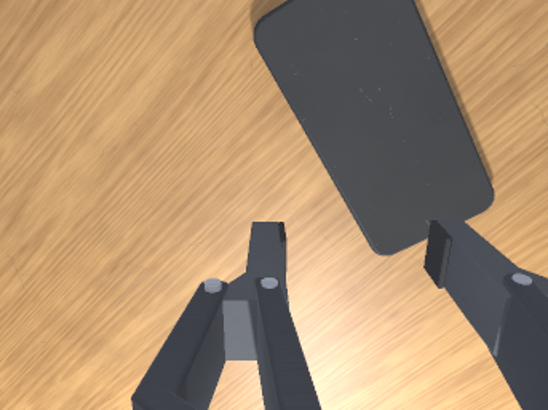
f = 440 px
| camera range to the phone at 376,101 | 22.1cm. |
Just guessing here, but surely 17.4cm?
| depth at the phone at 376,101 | 22.1cm. |
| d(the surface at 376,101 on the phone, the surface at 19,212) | 21.2cm. |
